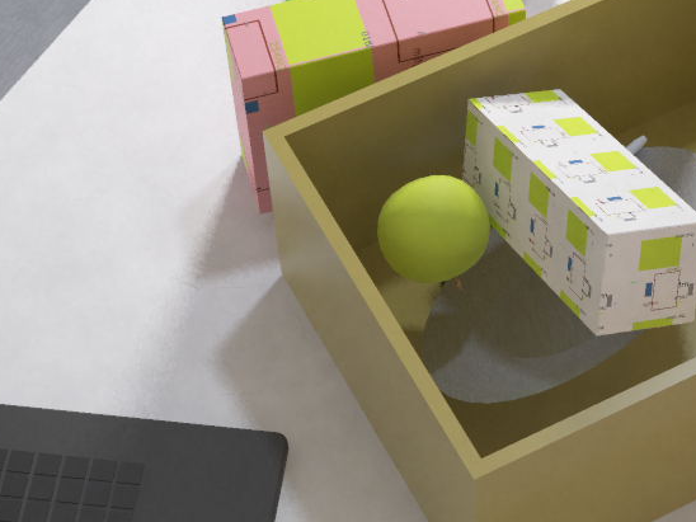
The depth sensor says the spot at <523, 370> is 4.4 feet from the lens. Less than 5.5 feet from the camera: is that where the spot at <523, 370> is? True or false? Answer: true
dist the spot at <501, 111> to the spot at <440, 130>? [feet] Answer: 0.2 feet
